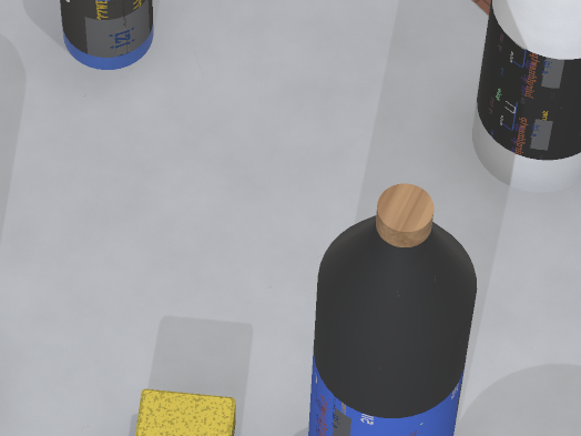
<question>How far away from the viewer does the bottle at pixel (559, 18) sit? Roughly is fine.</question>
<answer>about 1.6 metres</answer>
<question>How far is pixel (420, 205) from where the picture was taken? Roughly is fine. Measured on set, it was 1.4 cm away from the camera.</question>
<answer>Roughly 1.4 metres. The 1.4 cm figure must have the wrong number or unit.</answer>
